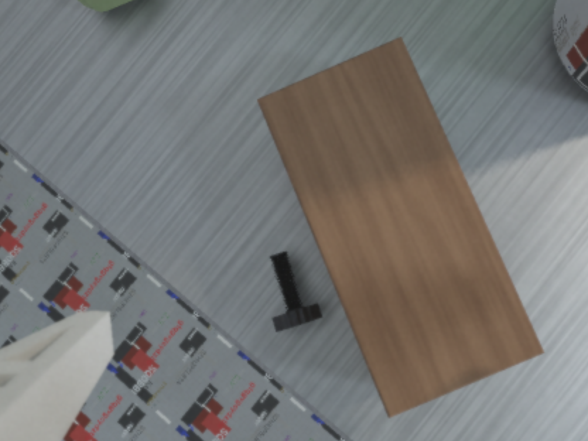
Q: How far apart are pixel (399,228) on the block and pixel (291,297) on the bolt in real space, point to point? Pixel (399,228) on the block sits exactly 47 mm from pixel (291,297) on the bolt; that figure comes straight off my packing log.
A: 47 mm
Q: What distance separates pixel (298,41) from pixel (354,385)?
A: 109 mm
